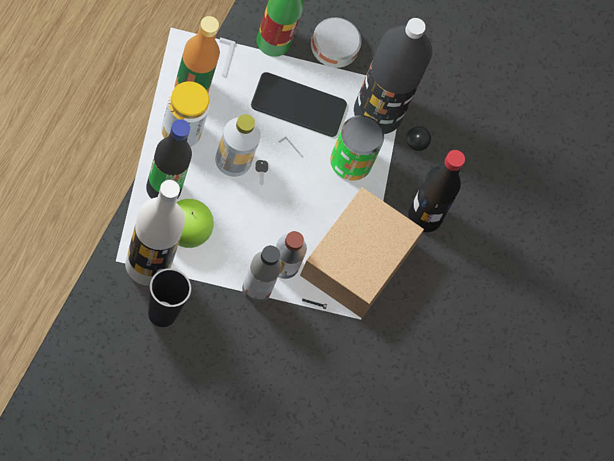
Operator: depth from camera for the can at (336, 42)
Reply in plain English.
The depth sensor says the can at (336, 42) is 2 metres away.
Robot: That's 2 metres.
